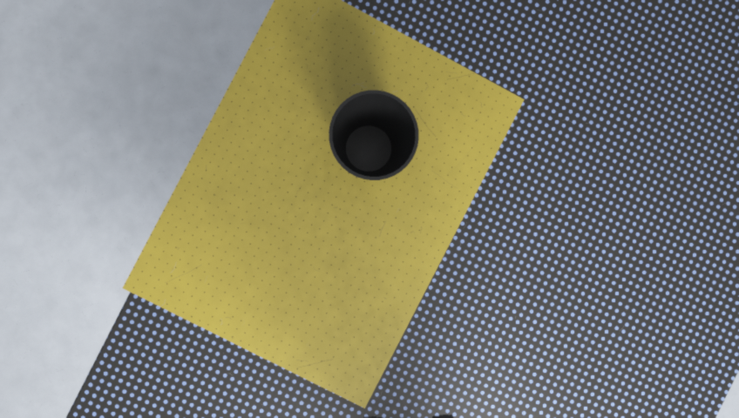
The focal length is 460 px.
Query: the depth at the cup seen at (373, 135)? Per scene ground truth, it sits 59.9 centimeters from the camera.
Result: 59.9 centimeters
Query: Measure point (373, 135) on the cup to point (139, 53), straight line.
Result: 145.1 centimeters
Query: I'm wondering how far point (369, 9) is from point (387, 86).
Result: 10.3 centimeters
